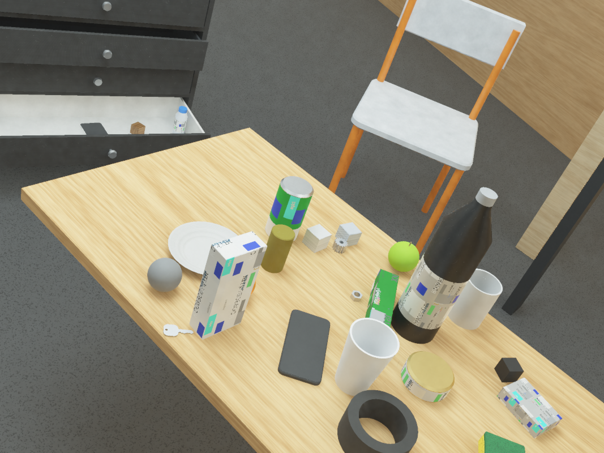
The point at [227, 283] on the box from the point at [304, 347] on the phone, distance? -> As the crow flies, the point at [227, 283] on the box to the point at [304, 347] on the phone is 191 mm.
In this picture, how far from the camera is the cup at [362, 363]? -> The camera depth at the cup at [362, 363] is 986 mm.
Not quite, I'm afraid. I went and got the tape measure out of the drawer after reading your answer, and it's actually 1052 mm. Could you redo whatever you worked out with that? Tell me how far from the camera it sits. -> Along the camera's viewing axis, the cup at [362, 363] is 1052 mm out.
